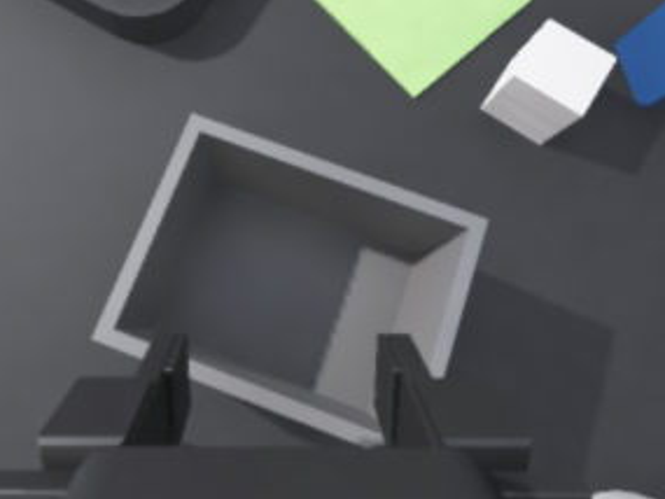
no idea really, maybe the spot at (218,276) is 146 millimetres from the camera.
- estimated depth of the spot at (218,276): 261 millimetres
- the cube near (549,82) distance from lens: 264 millimetres
